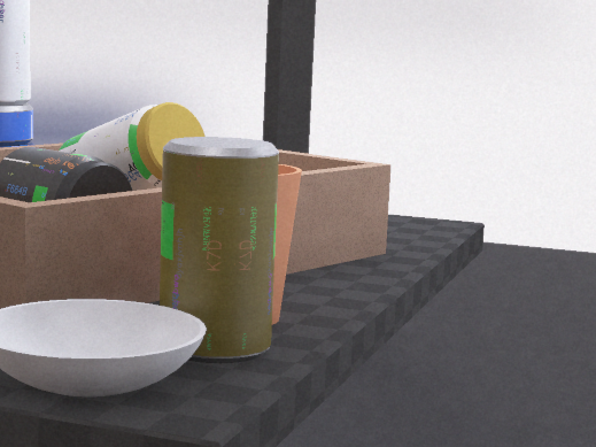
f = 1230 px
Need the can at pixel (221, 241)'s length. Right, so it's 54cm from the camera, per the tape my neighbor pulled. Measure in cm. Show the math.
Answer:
Distance: about 54.0 cm, as given
Opposite edges: (216, 362), (221, 137)
Size in the image = sqrt((221 - 216)^2 + (362 - 137)^2) = 225 px
True size = distance * size in the image / focal length = 54.0 * 225 / 1230 = 9.9 cm
